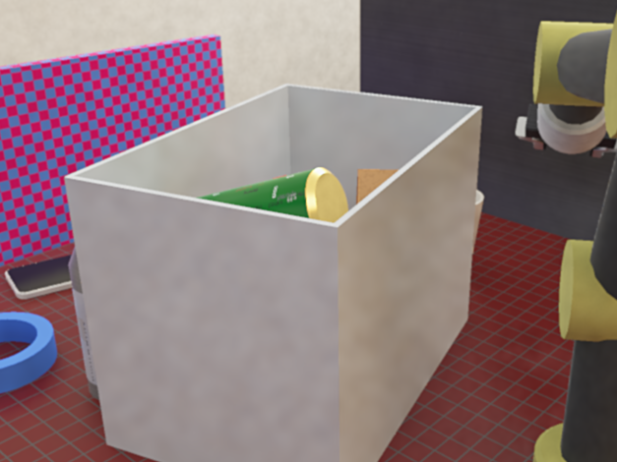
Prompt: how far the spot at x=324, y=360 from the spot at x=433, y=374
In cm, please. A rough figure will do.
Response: 23cm

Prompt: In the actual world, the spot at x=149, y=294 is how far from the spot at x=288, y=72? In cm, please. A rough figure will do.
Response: 401cm

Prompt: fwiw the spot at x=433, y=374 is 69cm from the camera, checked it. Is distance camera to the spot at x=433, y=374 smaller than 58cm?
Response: No

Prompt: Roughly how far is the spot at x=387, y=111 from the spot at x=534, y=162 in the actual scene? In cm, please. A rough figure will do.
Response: 44cm

